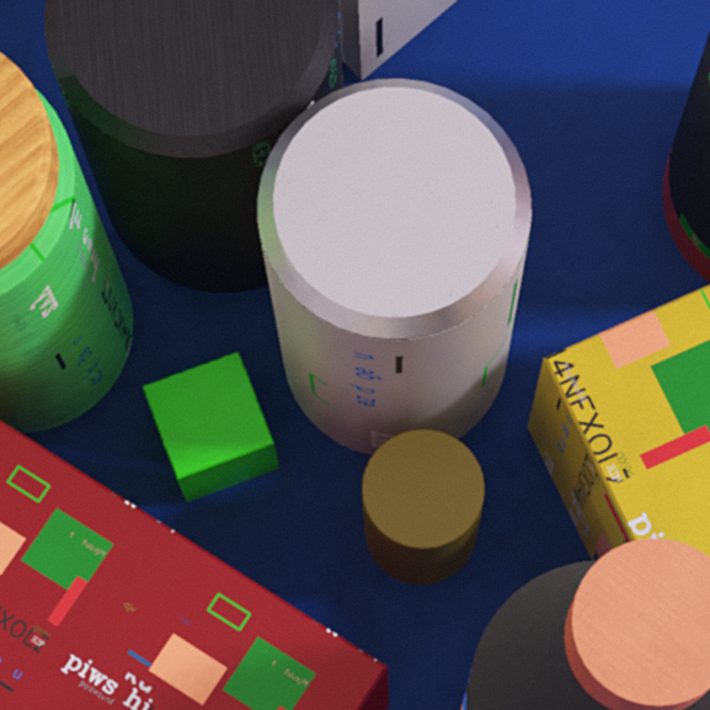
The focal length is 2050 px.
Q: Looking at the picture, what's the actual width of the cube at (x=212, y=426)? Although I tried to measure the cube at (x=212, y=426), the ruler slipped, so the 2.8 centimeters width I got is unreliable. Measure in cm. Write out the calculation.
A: Distance from the camera ≈ 57.5 cm
Edges: (164, 444), (259, 409)
Size in pixels = sqrt((259 - 164)^2 + (444 - 409)^2) = 101 px
True size = distance from the camera * size in pixels / focal length = 57.5 * 101 / 2050 = 2.8 cm
